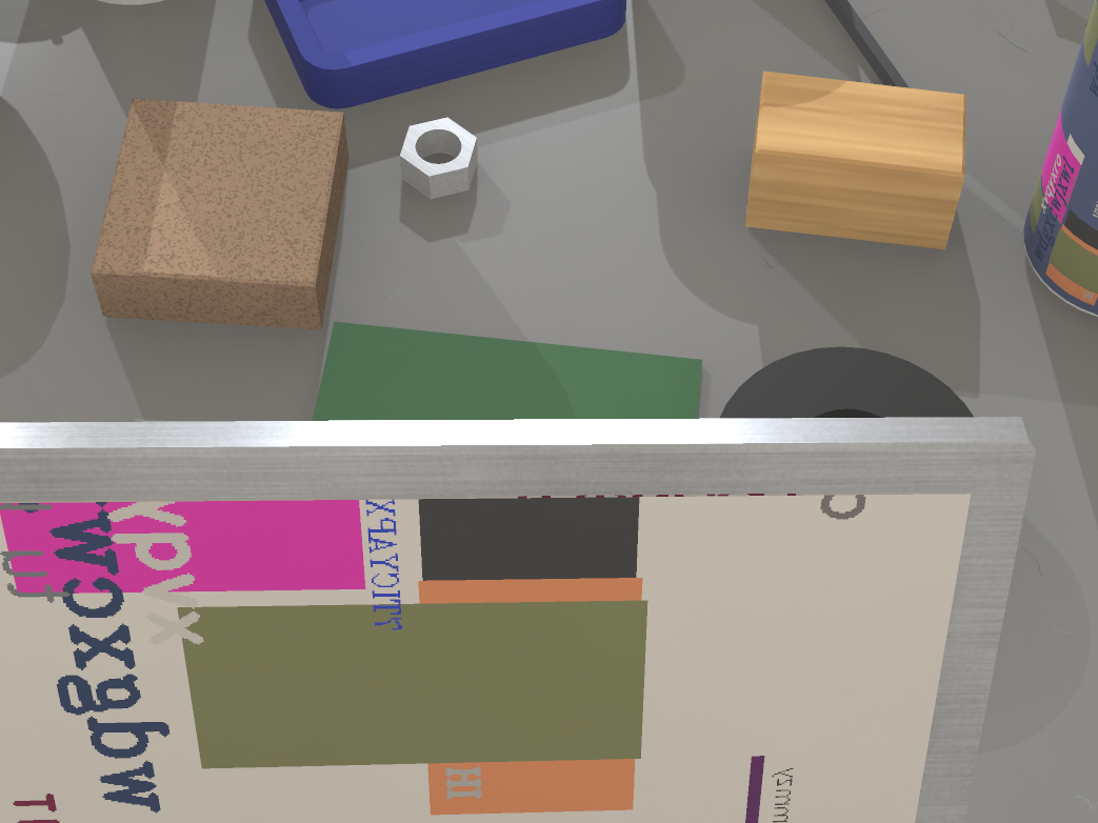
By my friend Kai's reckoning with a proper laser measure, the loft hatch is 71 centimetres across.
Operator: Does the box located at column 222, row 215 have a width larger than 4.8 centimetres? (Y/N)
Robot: Y
